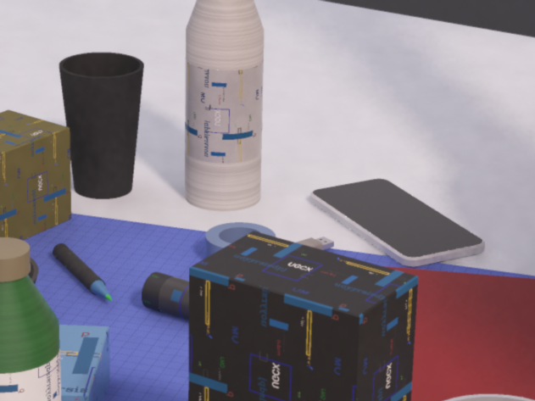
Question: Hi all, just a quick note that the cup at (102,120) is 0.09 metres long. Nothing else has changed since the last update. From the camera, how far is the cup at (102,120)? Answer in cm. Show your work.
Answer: Physical size = 9.0 cm (from the question)
Endpoints: (101, 52), (101, 198)
Size in the image = 198 − 52 = 146 px
Focal length ≈ 1870 px
Depth = focal length × physical size / size in the image = 1870 × 9.0 / 146 = 115.3 cm
